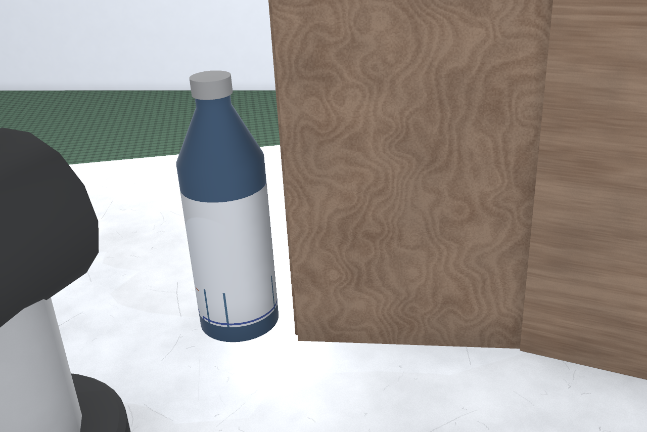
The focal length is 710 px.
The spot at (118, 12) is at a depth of 137.3 inches.
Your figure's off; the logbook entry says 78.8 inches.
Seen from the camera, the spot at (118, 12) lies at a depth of 78.8 inches.
